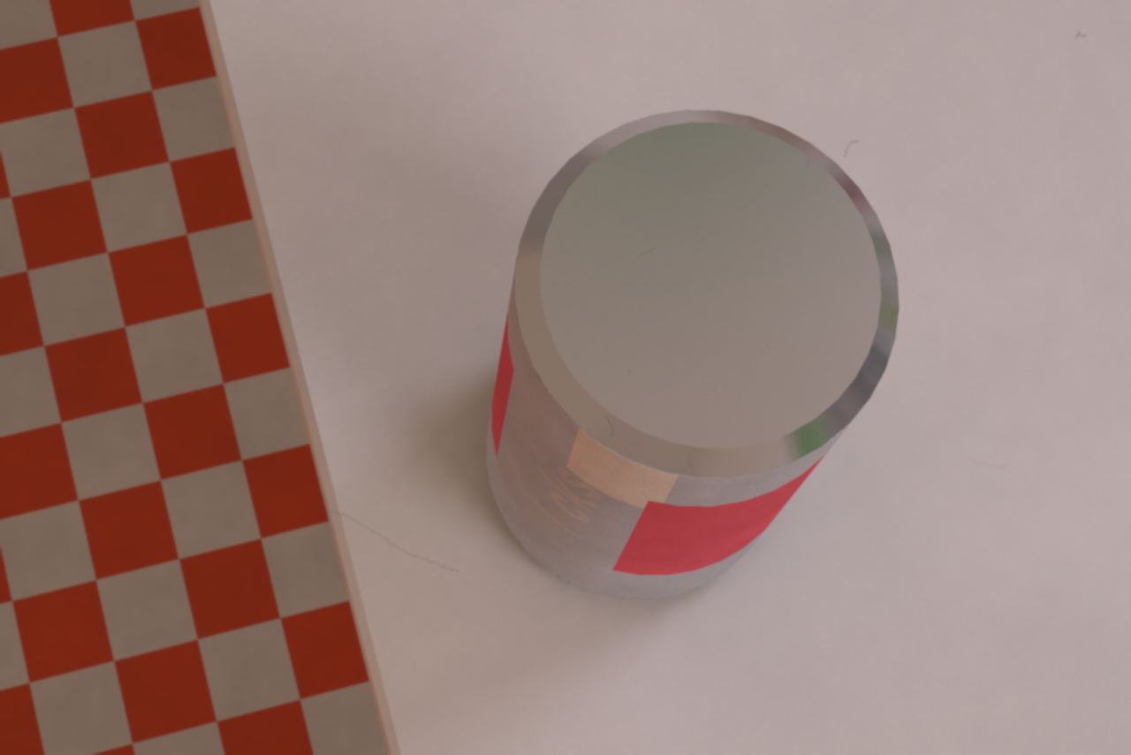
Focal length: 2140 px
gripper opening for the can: 6.4 cm.
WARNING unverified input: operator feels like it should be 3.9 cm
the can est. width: 6.4 cm.
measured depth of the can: 35.7 cm.
